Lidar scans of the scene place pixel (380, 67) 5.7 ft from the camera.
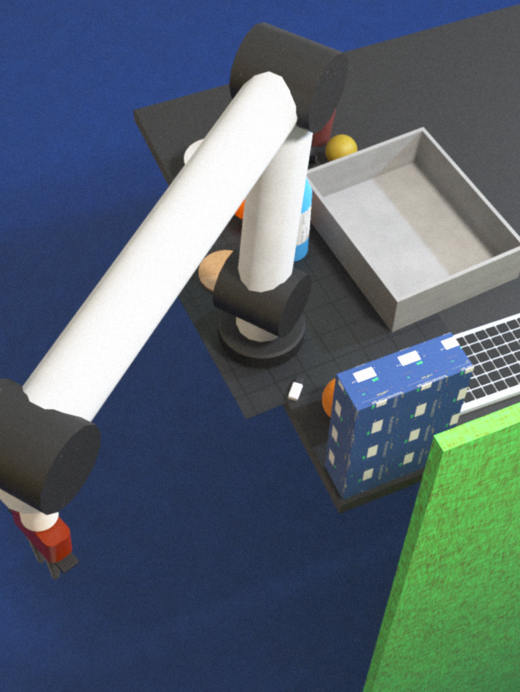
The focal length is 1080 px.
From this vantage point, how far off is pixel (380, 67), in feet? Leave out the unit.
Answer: 5.7
